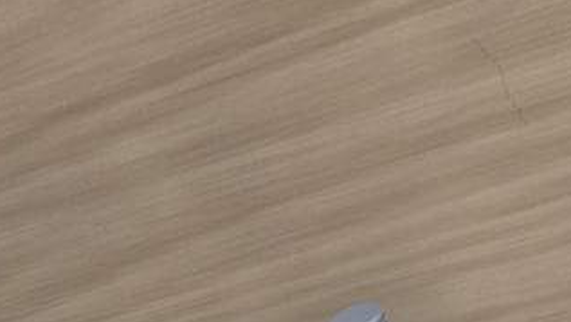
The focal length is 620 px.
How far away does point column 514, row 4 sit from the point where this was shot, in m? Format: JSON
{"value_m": 0.106}
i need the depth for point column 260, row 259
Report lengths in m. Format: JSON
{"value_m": 0.129}
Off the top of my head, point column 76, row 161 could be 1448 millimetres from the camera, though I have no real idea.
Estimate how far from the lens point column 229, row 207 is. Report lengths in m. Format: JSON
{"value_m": 0.128}
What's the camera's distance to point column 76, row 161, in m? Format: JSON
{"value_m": 0.133}
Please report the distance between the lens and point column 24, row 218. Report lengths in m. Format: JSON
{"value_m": 0.138}
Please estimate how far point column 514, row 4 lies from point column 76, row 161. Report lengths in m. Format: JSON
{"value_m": 0.09}
